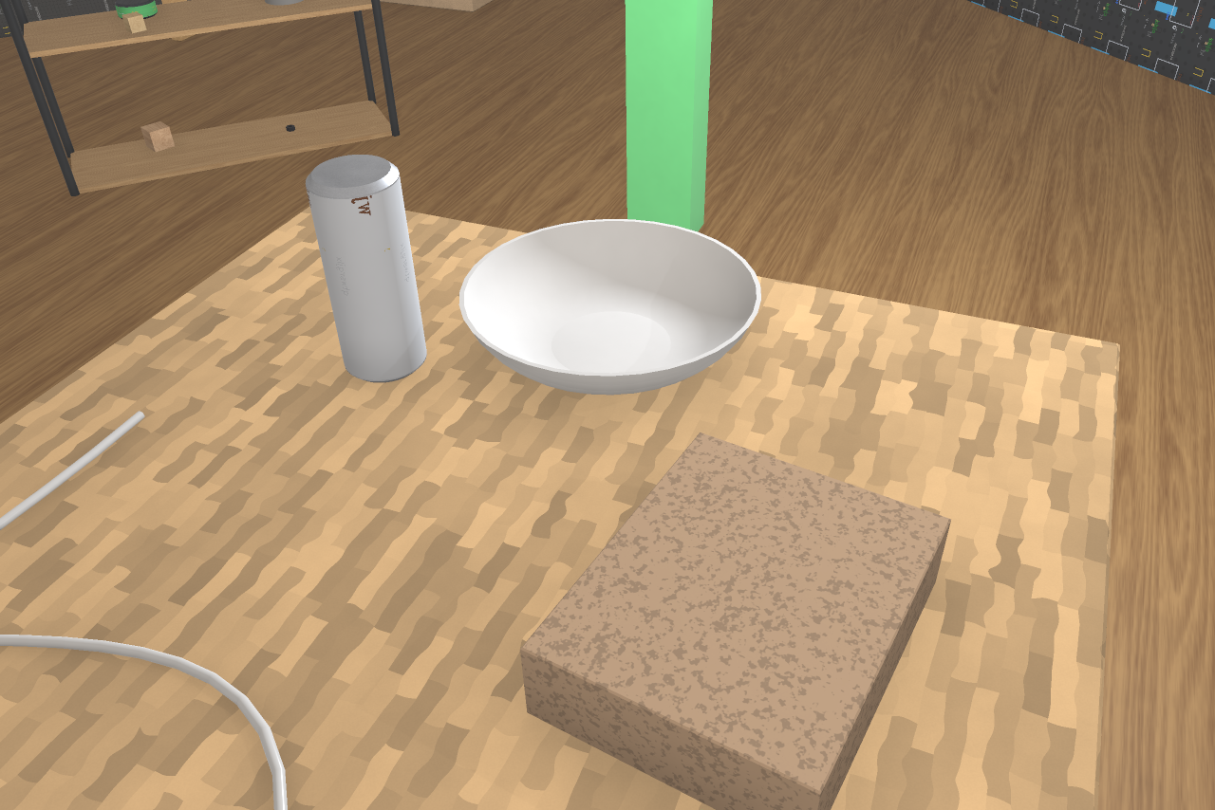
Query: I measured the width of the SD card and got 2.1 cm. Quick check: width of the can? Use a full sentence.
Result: The can measures 5.1 cm across.
